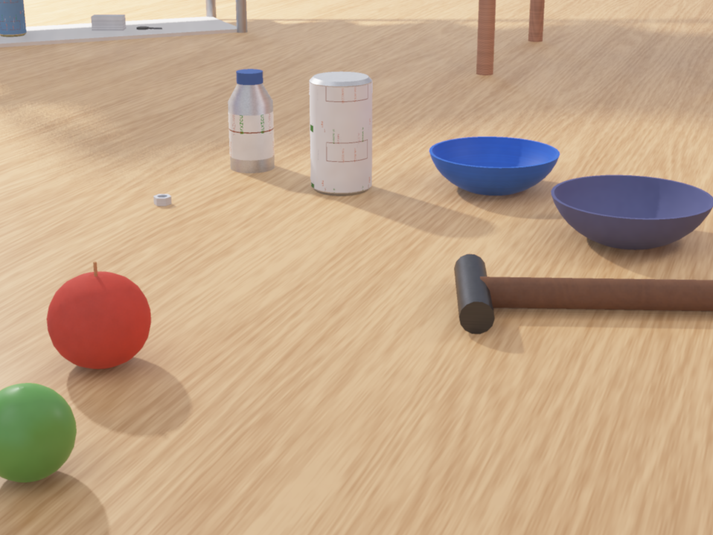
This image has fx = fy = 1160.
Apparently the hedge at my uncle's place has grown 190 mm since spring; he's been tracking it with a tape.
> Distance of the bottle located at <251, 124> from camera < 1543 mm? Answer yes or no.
yes
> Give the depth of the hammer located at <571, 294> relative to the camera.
Close to 914 mm.
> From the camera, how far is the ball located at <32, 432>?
I'd estimate 647 mm.
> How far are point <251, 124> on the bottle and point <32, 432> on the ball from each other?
approx 707 mm
